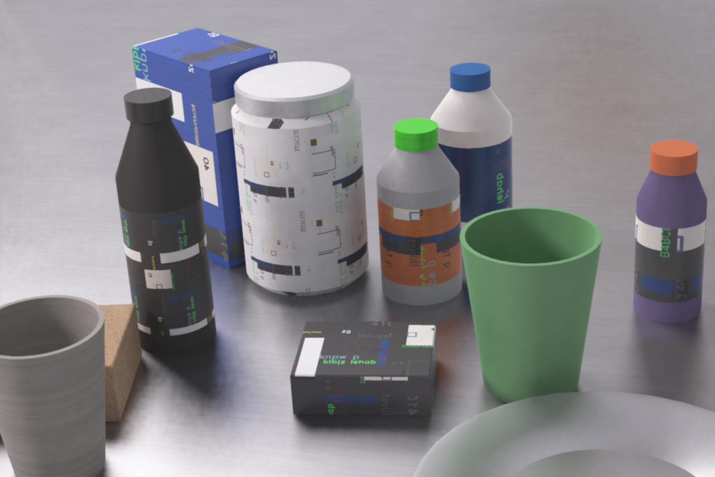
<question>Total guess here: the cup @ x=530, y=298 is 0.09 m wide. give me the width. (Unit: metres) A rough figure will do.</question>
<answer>Roughly 0.07 m.</answer>
